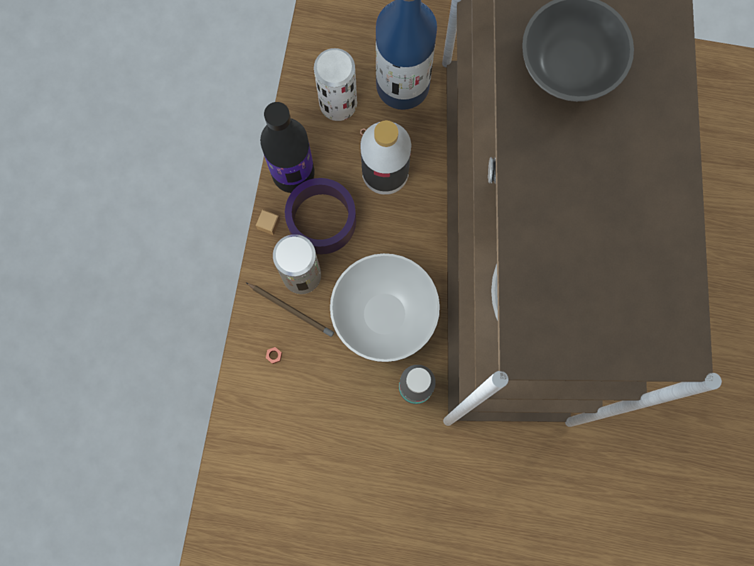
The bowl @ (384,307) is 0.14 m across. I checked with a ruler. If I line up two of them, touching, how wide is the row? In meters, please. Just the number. 0.28
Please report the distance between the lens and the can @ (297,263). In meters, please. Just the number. 1.22
